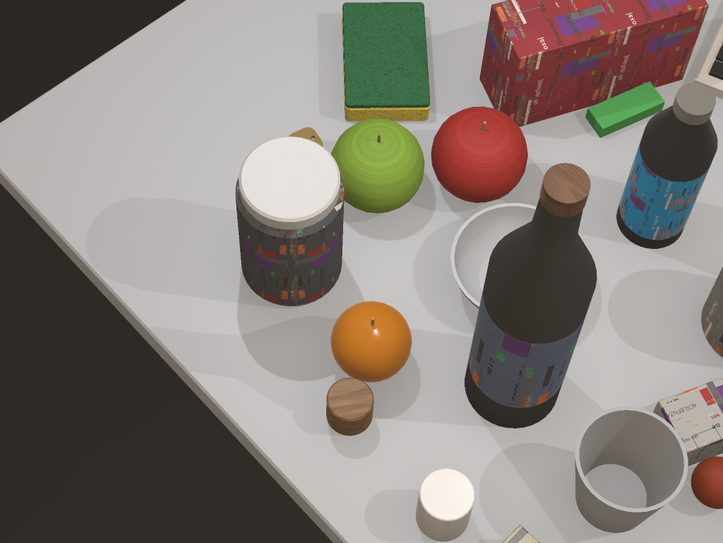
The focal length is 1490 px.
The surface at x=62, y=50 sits 2.277 meters from the camera.
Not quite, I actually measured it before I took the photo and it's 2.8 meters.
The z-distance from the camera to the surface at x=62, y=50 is 2.8 meters.
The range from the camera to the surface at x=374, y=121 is 1.527 meters.
